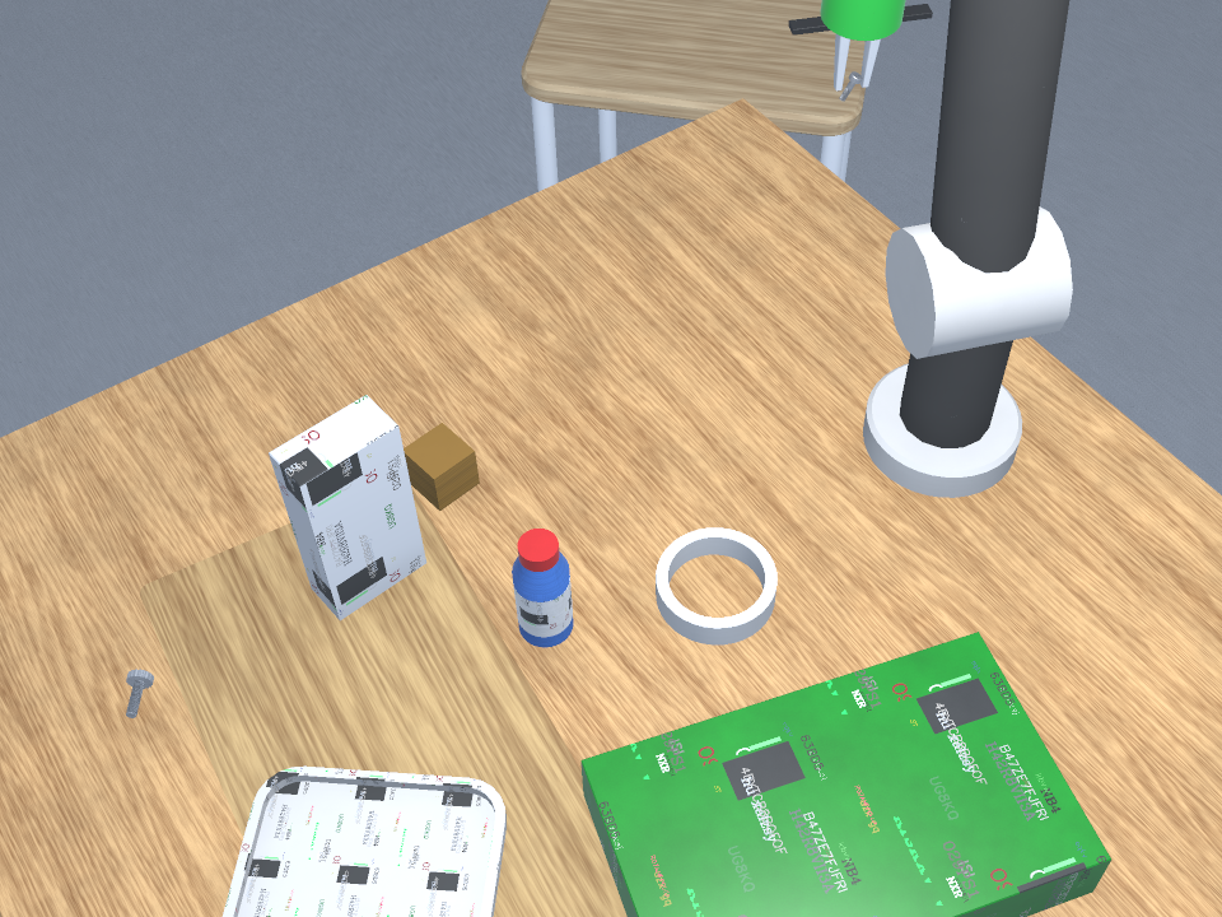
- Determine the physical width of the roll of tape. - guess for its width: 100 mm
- 93 mm
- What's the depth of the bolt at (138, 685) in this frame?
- 1103 mm
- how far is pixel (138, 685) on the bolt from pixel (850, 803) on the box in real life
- 532 mm
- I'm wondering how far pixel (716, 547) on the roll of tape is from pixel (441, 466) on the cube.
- 231 mm
